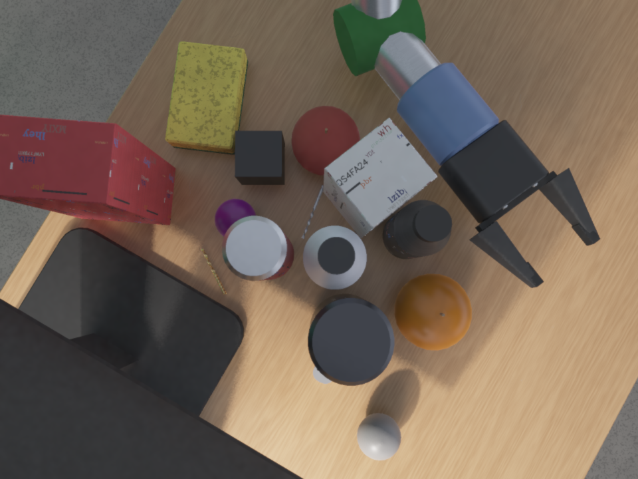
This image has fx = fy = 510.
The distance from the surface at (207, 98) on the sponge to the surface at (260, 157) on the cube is 89 mm.
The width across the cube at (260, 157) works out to 49 mm.
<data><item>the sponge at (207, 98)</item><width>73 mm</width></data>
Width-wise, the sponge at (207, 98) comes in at 73 mm.
